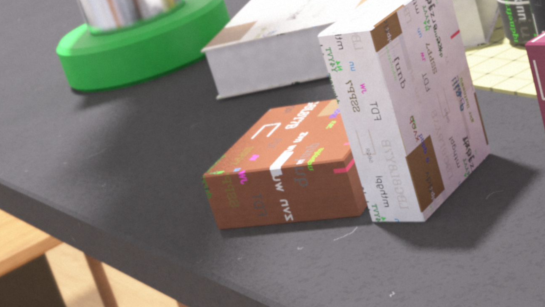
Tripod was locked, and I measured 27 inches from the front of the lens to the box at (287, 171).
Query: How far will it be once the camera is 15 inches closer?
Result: 12 inches.
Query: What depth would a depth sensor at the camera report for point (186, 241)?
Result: Around 29 inches.
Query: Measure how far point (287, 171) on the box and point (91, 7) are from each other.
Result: Around 21 inches.
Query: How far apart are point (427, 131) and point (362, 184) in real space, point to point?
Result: Around 2 inches.
